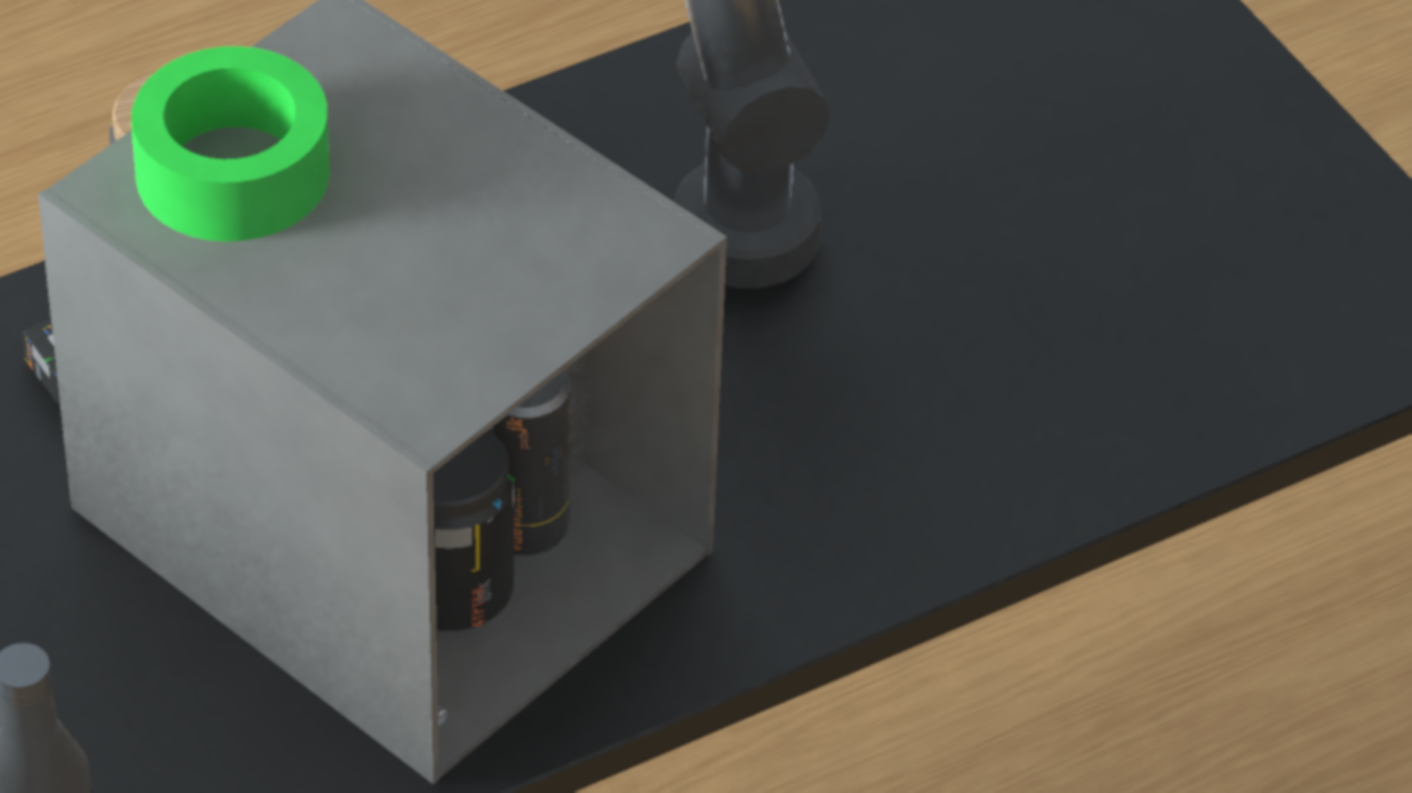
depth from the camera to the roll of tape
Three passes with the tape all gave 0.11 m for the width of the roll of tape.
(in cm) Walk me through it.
True span = 11.0 cm (given)
Edges: (134, 143), (328, 143)
Span in the image = 328 − 134 = 194 px
Focal length ≈ 4580 px
Distance from the camera = focal length × true span ÷ span in the image = 4580 × 11.0 ÷ 194 = 259.7 cm
